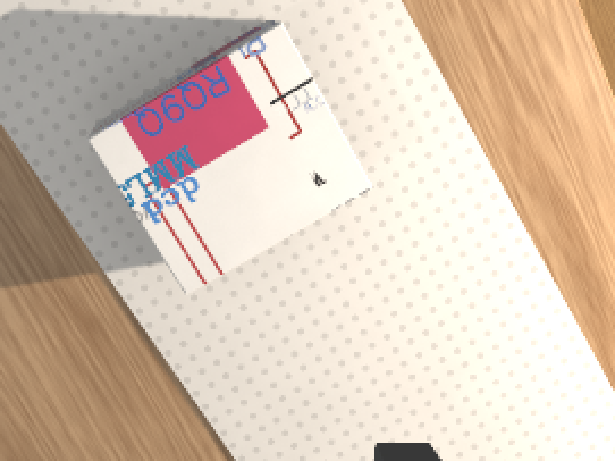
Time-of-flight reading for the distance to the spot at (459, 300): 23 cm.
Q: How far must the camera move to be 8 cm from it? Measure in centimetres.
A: 15
